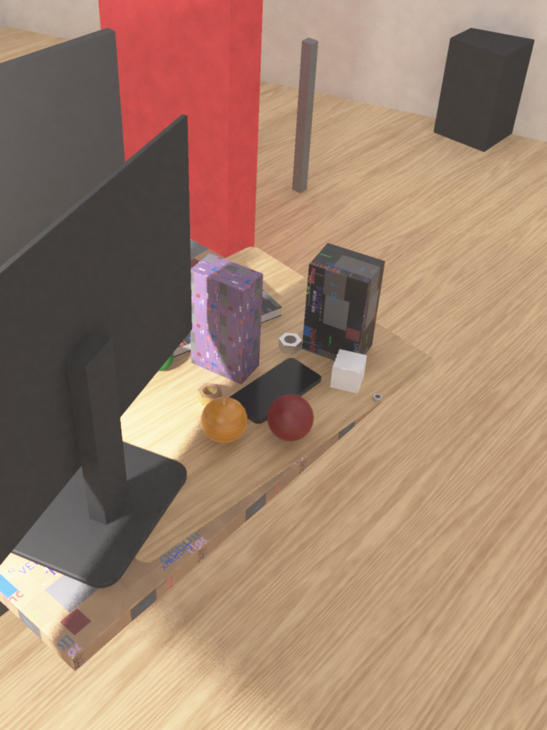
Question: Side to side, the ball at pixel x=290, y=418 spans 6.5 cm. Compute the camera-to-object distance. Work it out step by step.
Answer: Physical span ≈ 6.5 cm (given)
Endpoints: (267, 417), (313, 417)
Apparent span = 313 - 267 = 46 px
Focal length ≈ 870 px
Distance = focal length * physical span / apparent span = 870 * 6.5 / 46 = 122.9 cm
